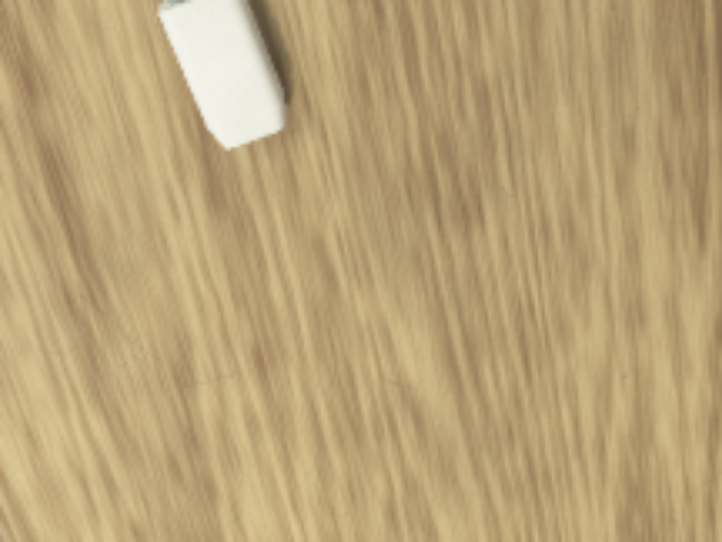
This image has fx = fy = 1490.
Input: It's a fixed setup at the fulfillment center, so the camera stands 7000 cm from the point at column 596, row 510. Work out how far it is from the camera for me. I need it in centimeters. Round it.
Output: It looks closer to 40 cm, so I'd double-check that 7000 cm.
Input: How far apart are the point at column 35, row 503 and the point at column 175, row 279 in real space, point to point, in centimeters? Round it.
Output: 8 cm.
